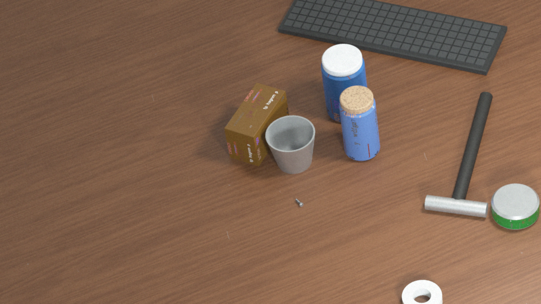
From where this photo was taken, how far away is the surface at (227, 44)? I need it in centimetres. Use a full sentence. Measured from the camera, the surface at (227, 44) is 363 centimeters away.
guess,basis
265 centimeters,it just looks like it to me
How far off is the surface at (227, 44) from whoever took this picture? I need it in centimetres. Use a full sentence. The camera sees the surface at (227, 44) at a depth of 363 centimeters.
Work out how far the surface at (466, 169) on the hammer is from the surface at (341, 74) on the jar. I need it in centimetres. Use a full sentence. As the crow flies, the surface at (466, 169) on the hammer to the surface at (341, 74) on the jar is 29 centimeters.
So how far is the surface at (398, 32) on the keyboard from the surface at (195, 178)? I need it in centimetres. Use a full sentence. In the real scene, the surface at (398, 32) on the keyboard and the surface at (195, 178) are separated by 52 centimeters, point to point.
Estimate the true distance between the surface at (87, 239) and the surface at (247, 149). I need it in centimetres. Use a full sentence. Going straight from the surface at (87, 239) to the surface at (247, 149) covers 34 centimeters.
